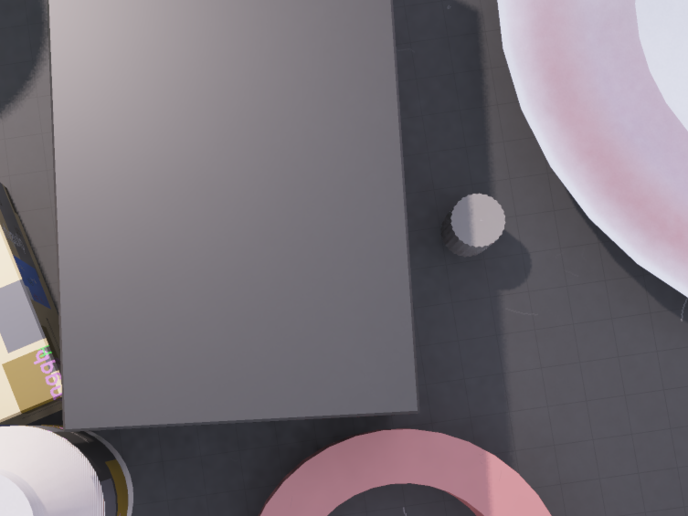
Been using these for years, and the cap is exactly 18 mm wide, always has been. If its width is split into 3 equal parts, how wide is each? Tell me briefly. That would be 6 mm.
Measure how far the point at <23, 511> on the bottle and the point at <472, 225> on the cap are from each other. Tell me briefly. I get 140 mm.
